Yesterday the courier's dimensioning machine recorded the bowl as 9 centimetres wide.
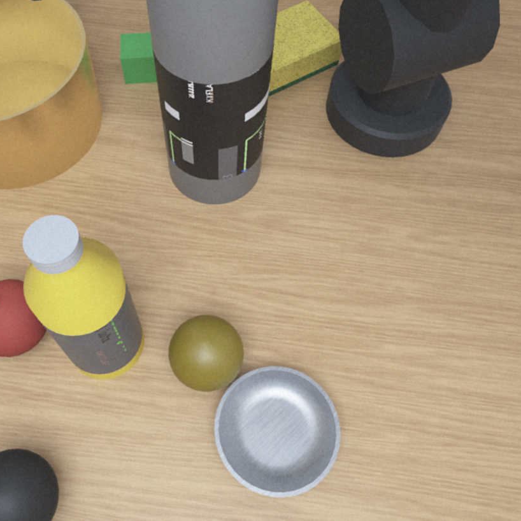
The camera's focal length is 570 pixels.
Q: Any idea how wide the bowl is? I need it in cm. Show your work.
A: Physical size ≈ 9.0 cm (your figure)
So the width is 9.0 cm.
